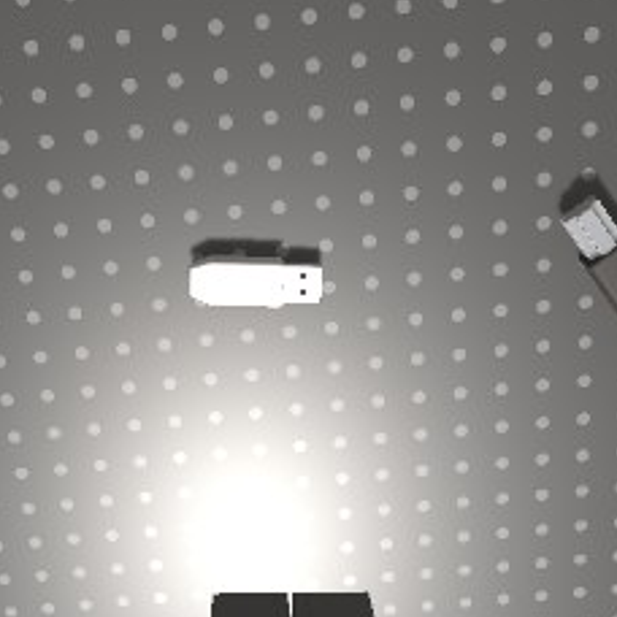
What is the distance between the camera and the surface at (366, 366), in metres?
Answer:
Approx. 0.36 meters.
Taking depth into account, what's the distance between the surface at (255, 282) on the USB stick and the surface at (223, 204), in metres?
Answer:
Approx. 0.026 meters.
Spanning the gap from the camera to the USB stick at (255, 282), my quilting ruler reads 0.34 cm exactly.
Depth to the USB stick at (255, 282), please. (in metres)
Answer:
About 0.339 meters, going by the photo. Is 0.34 cm a typo?
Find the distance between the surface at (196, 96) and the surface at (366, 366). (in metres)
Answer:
Approx. 0.102 meters.
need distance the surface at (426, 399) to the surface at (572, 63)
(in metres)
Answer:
Approx. 0.112 meters.
